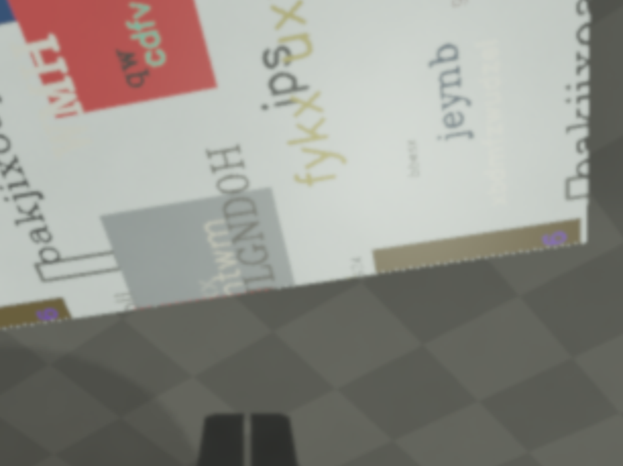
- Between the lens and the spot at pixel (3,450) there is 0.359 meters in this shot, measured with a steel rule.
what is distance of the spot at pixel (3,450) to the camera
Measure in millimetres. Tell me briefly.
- According to the information above, 359mm.
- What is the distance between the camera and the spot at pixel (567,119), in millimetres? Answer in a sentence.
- It's 241mm away.
